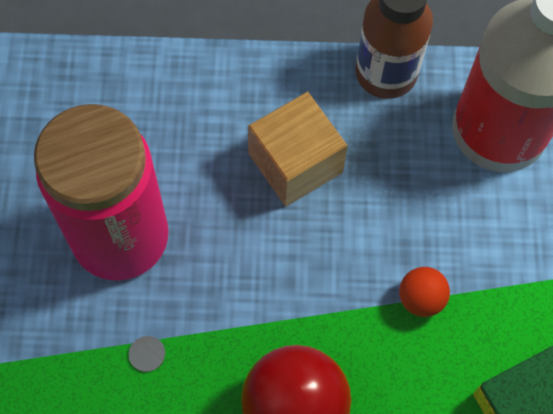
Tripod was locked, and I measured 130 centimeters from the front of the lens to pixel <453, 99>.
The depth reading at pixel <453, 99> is 130 centimeters.
